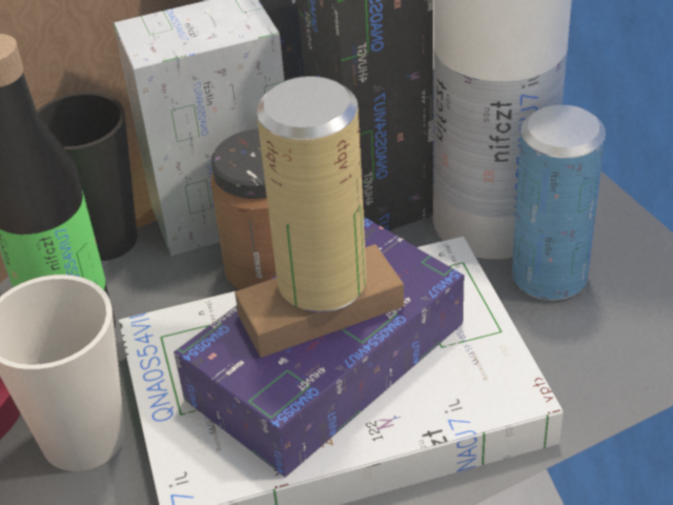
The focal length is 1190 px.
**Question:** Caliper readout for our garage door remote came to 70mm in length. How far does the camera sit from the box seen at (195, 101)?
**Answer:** about 803mm

